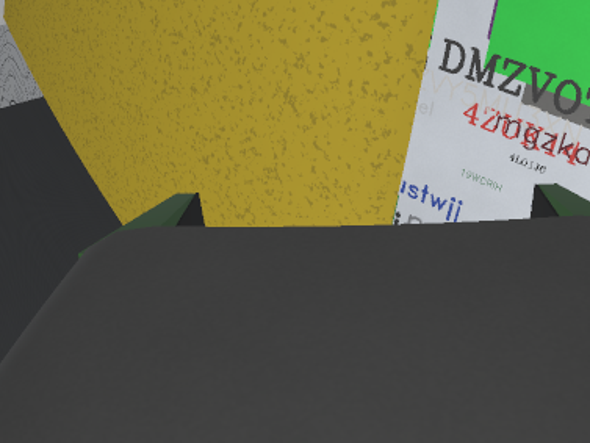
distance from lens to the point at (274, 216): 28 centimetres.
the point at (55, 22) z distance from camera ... 39.6 centimetres
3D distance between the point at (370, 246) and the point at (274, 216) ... 20.9 centimetres
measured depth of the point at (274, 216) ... 28 centimetres
